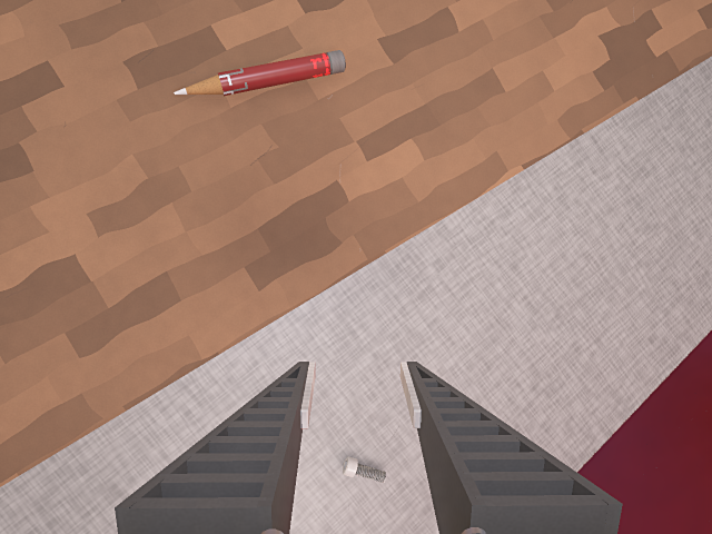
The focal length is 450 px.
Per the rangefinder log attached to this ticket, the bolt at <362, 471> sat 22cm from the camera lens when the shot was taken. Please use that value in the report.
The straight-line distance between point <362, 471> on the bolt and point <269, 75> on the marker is 20cm.
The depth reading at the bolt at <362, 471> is 22cm.
